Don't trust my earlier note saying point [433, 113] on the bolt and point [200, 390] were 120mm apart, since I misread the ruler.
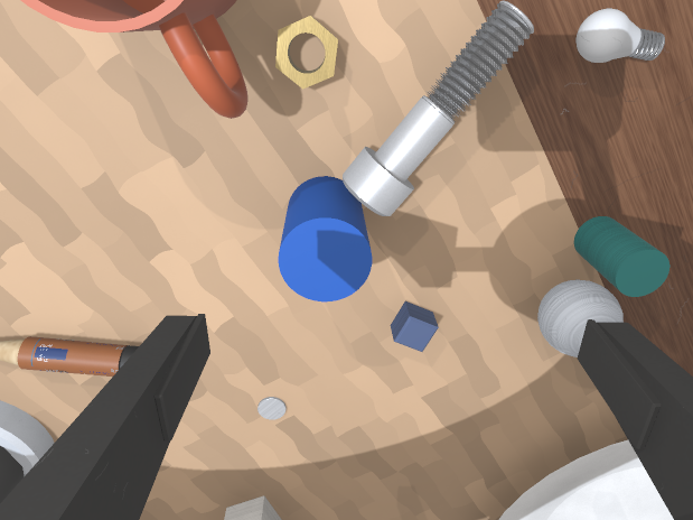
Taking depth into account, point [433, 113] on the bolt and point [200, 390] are 218mm apart.
